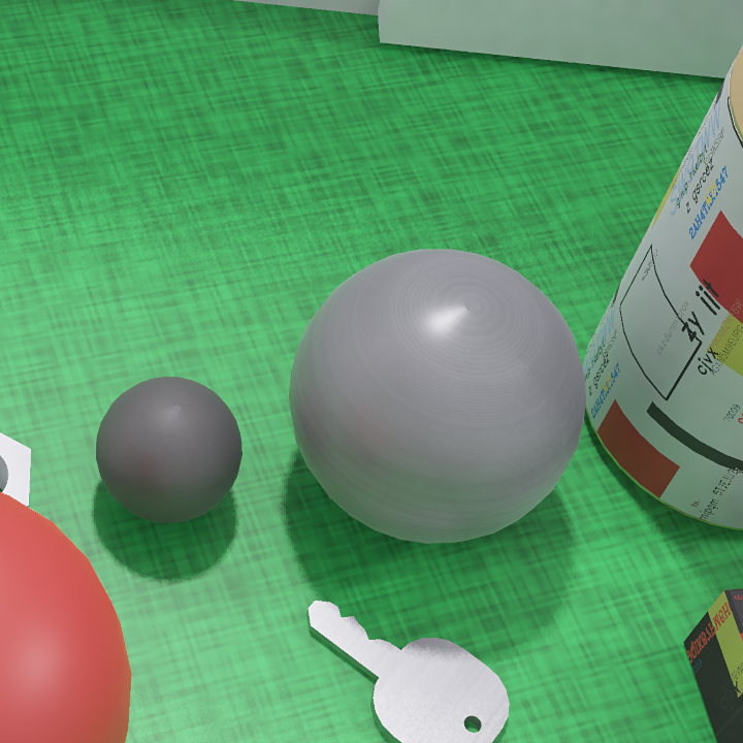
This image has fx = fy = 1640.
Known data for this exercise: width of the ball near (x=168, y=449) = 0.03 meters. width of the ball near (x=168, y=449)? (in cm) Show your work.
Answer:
Real size = 3.0 cm (your figure)
There's nothing to calculate: the width is 3.0 cm.
